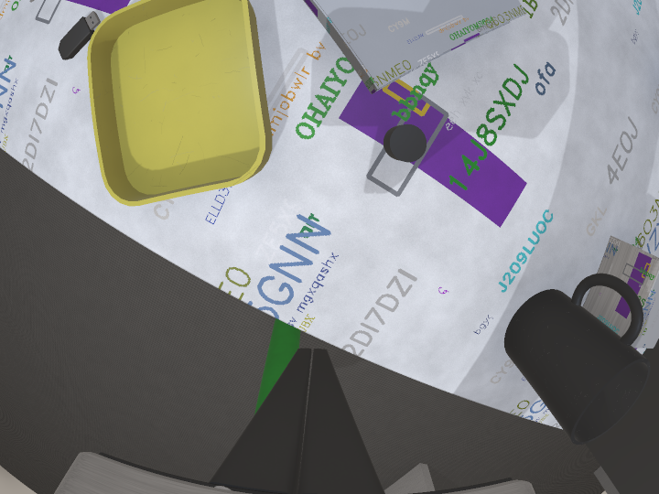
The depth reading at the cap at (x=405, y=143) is 7 inches.
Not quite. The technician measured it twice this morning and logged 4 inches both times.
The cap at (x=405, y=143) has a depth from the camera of 4 inches.
